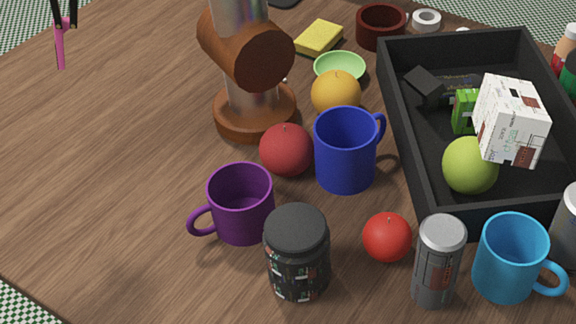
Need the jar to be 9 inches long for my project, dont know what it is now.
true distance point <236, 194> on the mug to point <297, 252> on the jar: 8.4 inches.
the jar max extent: 4.9 inches.
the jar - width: 2.9 inches.
